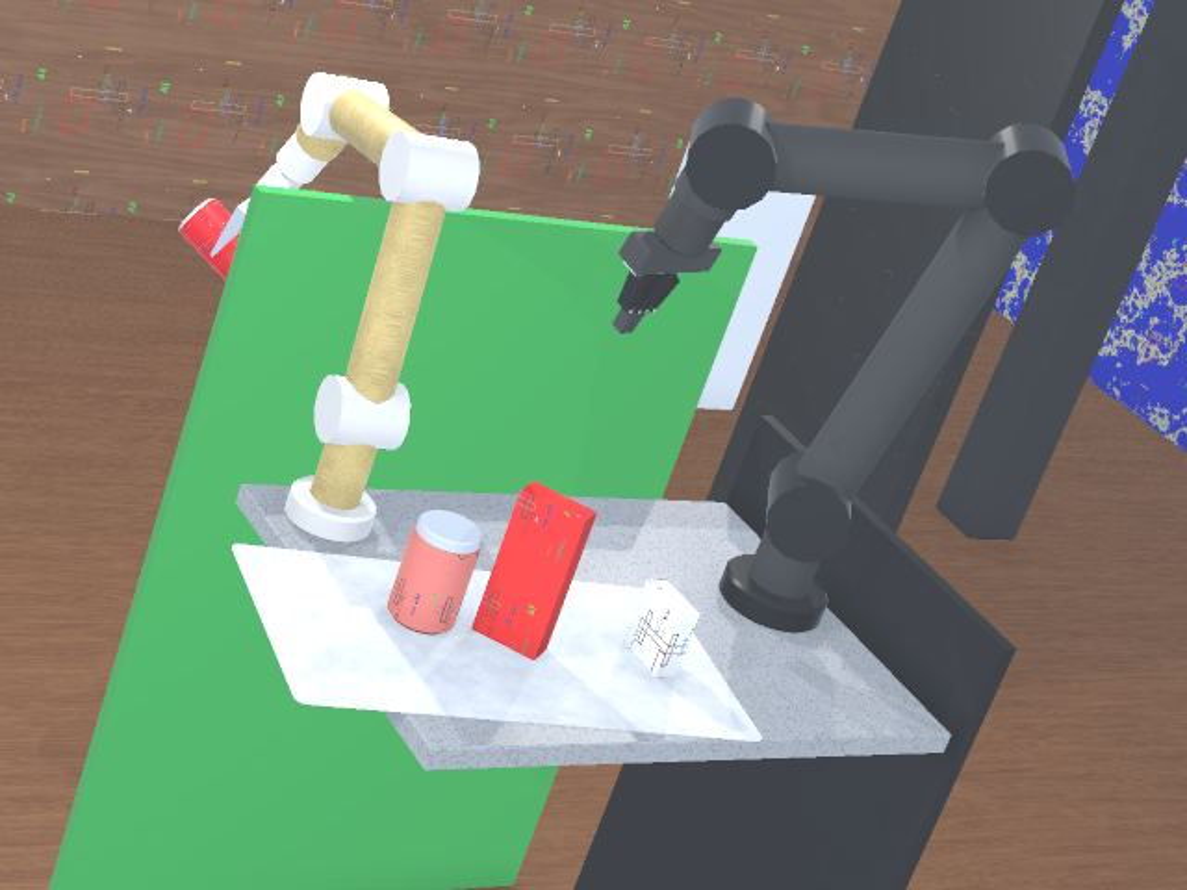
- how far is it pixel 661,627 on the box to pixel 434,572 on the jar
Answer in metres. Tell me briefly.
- It comes to 0.29 m.
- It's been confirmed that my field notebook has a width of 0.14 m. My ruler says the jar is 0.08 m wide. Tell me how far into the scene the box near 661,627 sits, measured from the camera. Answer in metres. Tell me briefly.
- The camera is 3.09 m from the box near 661,627.
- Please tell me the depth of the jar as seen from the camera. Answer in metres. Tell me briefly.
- 2.96 m from the camera.
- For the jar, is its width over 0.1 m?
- Nope.
